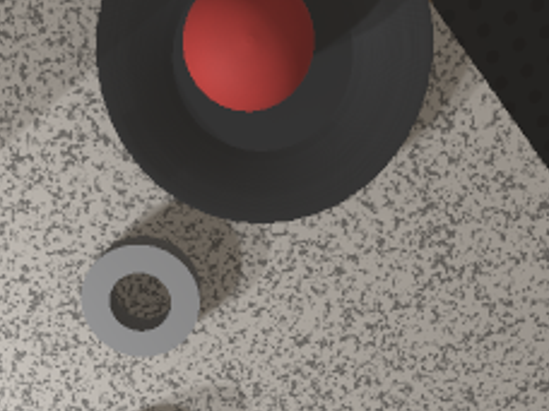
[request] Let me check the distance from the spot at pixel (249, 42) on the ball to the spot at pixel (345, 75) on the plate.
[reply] 75 millimeters
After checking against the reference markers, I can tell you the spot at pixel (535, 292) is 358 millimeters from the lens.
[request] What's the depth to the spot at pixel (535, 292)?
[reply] 358 millimeters
